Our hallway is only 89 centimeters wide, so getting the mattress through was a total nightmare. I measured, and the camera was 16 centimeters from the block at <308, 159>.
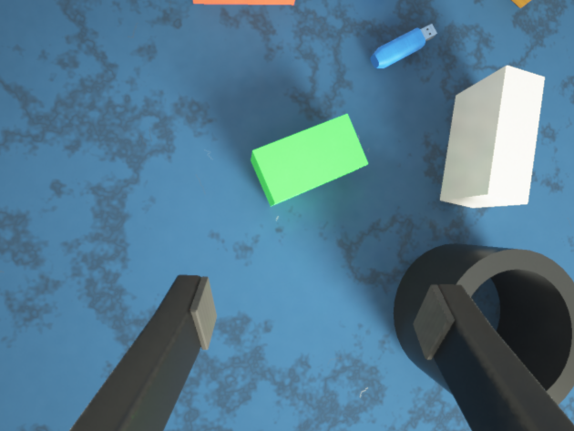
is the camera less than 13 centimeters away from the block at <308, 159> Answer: No
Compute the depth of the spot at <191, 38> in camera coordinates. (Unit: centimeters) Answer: 18 centimeters
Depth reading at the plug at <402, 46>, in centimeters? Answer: 19 centimeters
